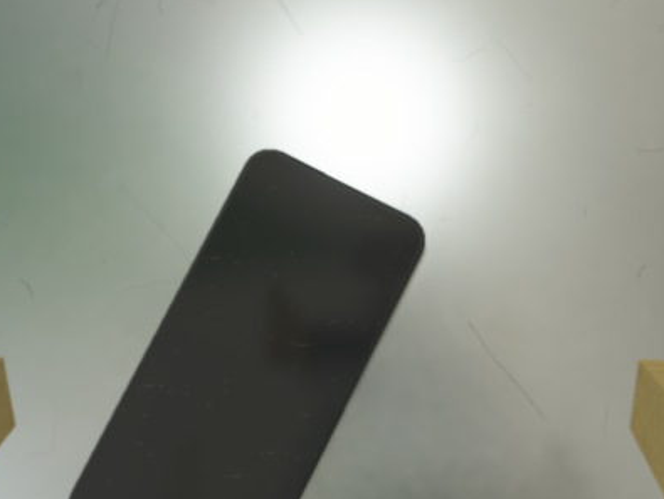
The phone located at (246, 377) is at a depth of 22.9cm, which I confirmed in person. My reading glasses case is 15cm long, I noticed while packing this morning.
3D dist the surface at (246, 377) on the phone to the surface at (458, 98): 12.7cm
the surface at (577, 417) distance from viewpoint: 22.6cm
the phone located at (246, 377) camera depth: 22.9cm
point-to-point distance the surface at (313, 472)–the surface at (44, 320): 11.3cm
